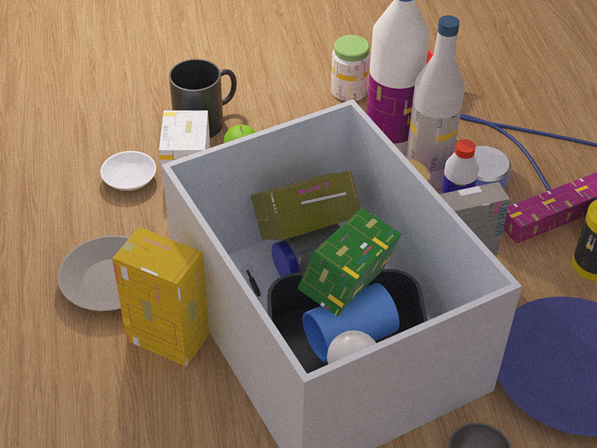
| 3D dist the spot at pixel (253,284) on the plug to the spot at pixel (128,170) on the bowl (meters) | 0.33 |
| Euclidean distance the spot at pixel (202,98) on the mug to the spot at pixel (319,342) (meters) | 0.5 |
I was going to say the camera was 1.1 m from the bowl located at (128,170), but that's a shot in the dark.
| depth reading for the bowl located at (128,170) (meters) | 1.66 |
